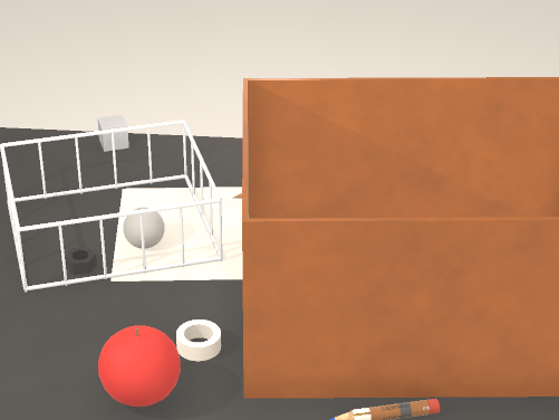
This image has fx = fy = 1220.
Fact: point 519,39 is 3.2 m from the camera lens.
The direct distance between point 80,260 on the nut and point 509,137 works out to 0.5 m.
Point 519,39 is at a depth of 3.2 m.
